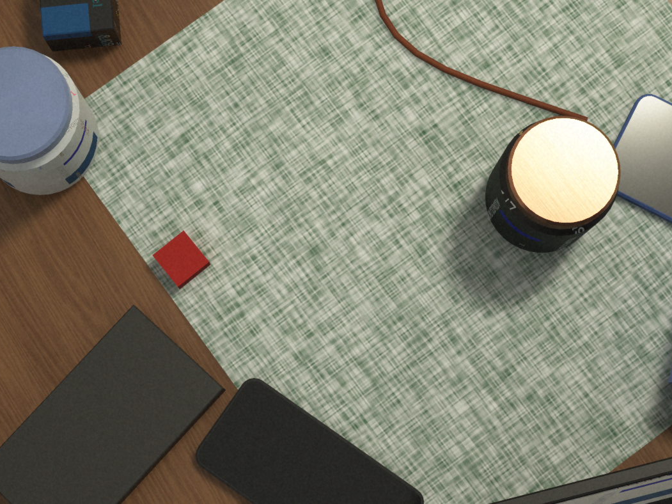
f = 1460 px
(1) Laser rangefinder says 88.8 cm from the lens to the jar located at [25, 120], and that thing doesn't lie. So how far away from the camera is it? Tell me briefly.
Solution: Relative to the camera, the jar located at [25, 120] sits at a depth of 88.8 cm.
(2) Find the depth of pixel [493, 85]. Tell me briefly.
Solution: Pixel [493, 85] sits 100.4 cm from the camera.
